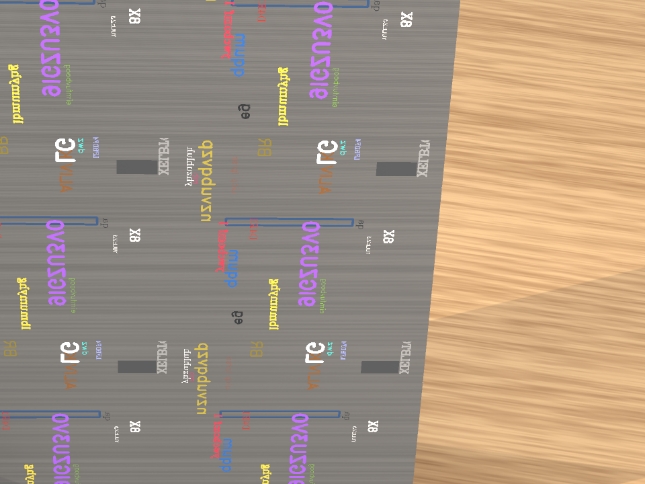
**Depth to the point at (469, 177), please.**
Its depth is about 1112 millimetres.

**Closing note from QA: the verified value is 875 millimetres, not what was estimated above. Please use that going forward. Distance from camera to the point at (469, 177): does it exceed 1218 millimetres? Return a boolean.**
False

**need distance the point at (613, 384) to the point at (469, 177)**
Straight line: 127 millimetres.

